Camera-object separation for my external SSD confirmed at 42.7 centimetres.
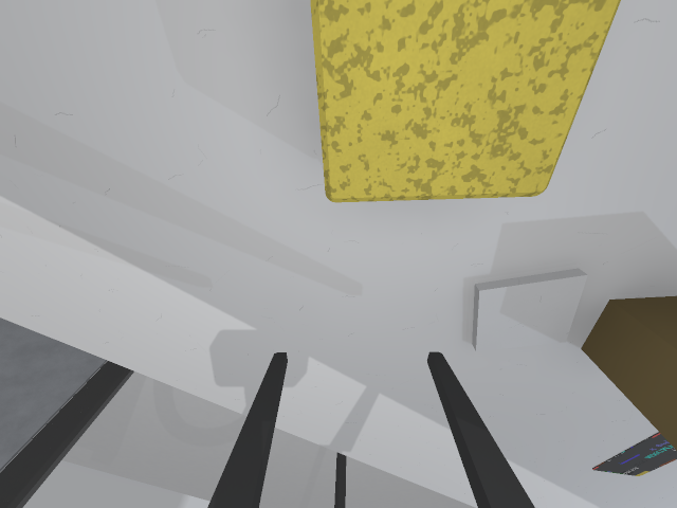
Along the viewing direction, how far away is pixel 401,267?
13.7 centimetres

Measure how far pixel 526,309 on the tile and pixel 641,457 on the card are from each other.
26.5 centimetres

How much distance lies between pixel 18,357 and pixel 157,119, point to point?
126.4 centimetres

